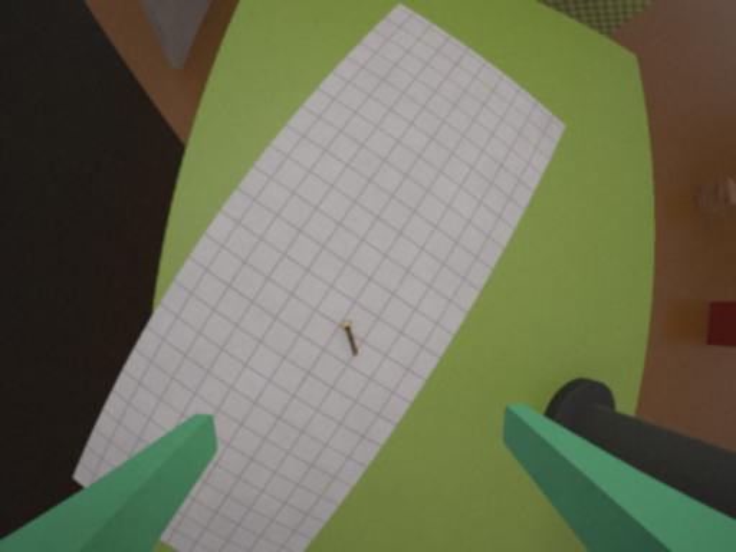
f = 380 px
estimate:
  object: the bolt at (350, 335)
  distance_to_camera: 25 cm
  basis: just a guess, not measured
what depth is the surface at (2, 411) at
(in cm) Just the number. 37.7
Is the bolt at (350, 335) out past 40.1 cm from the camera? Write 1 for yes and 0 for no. 0
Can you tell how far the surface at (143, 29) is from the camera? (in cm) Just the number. 114.8
